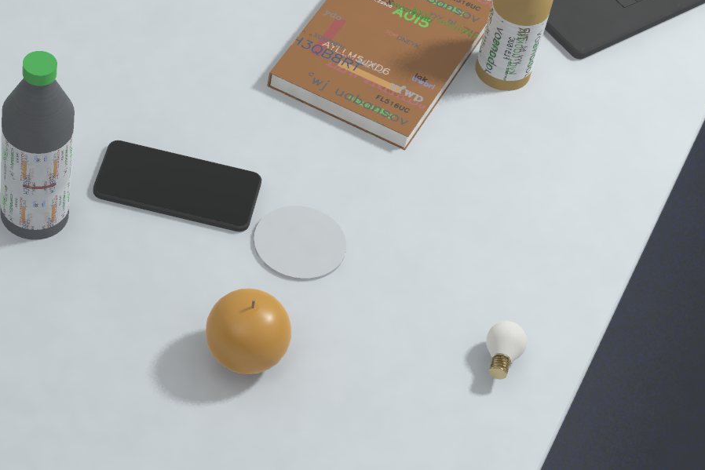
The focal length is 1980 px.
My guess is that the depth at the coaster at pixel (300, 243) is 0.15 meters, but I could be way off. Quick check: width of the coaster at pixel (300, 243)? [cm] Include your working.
Depth ≈ 187.4 cm
Endpoints: (253, 243), (345, 243)
Apparent size = 345 - 253 = 92 px
Real size = depth * apparent size / focal length = 187.4 * 92 / 1980 = 8.7 cm
